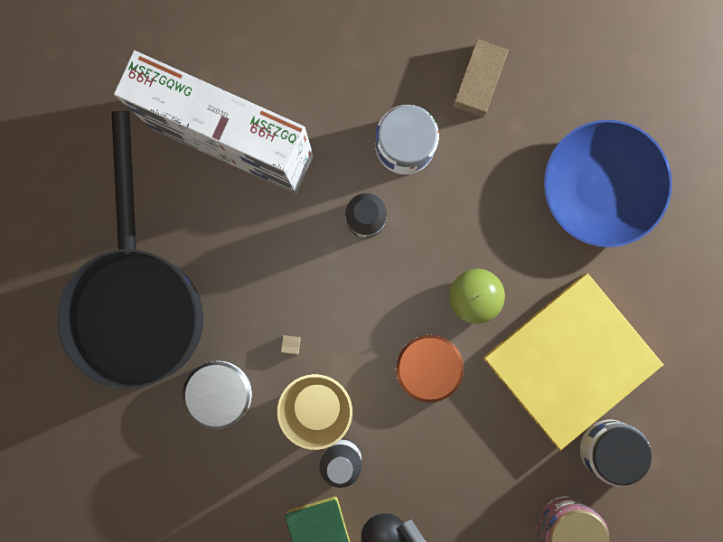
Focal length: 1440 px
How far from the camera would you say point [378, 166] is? Roughly 1.84 metres.
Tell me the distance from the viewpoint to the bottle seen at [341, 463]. Roughly 1.68 metres.
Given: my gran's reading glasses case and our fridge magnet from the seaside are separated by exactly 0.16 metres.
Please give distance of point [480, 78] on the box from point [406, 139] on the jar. Roughly 0.14 metres.
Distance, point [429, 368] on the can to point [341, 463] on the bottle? Roughly 0.19 metres.
